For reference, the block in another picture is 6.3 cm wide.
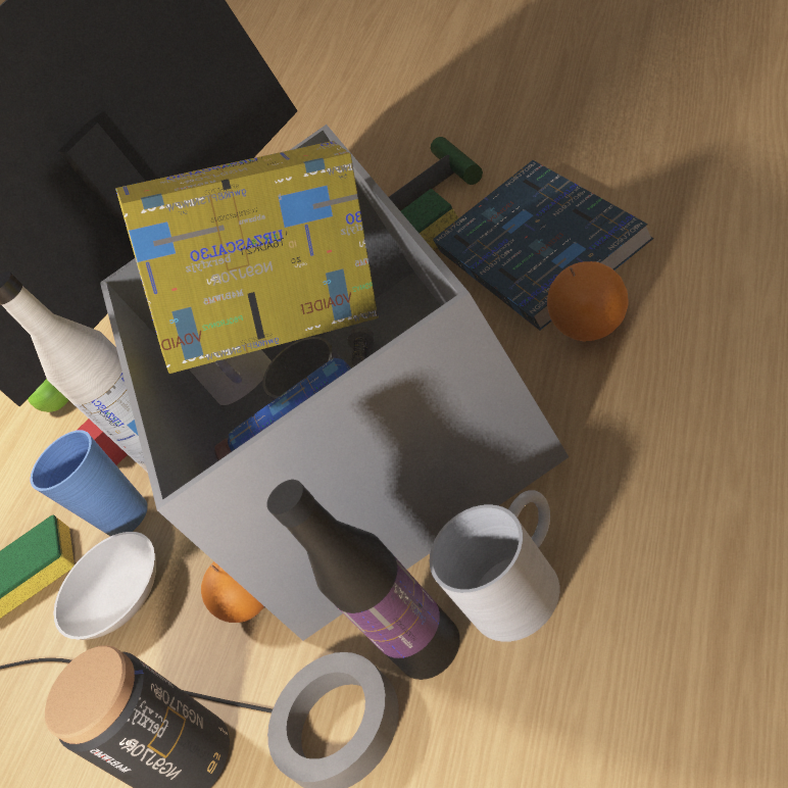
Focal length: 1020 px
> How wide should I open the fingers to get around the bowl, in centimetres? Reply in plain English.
Close to 12.9 cm.
